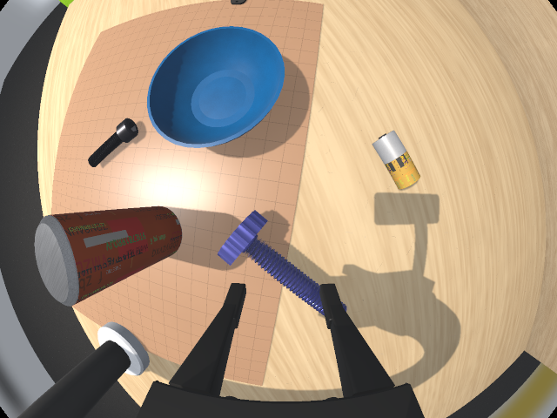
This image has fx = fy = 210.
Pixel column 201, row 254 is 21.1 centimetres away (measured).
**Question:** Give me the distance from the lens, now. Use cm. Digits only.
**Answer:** 21.1

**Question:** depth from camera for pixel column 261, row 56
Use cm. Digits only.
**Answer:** 17.2

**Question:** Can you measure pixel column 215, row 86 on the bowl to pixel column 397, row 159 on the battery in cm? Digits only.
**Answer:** 20.1

